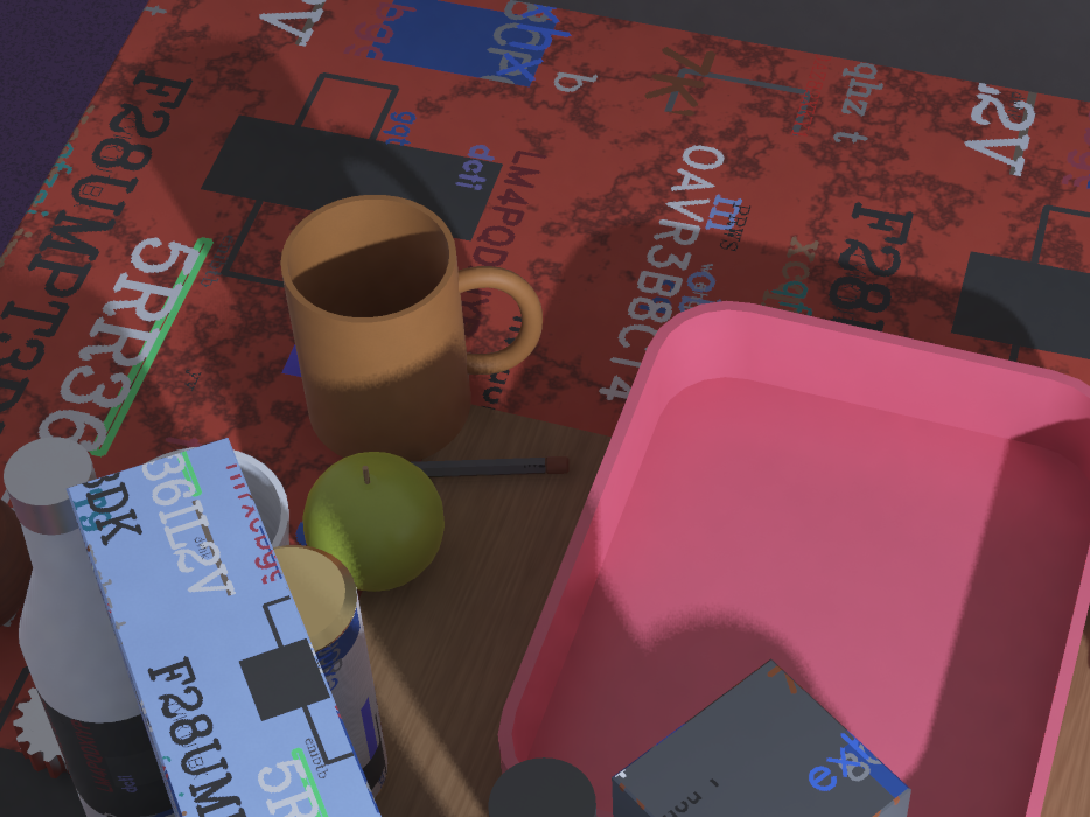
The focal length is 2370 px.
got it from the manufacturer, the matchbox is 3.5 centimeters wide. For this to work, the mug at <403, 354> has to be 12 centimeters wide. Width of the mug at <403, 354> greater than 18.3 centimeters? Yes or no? No.
